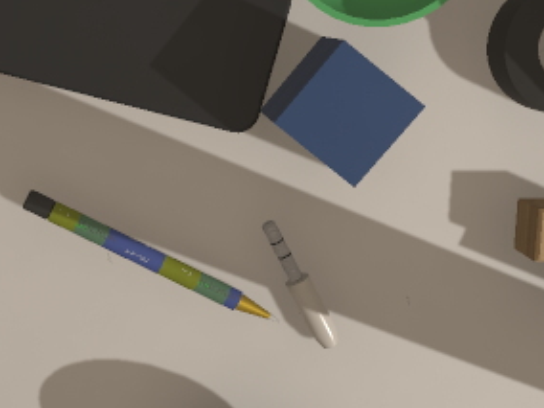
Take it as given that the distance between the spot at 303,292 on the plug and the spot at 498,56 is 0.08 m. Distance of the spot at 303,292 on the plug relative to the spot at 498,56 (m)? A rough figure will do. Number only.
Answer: 0.08
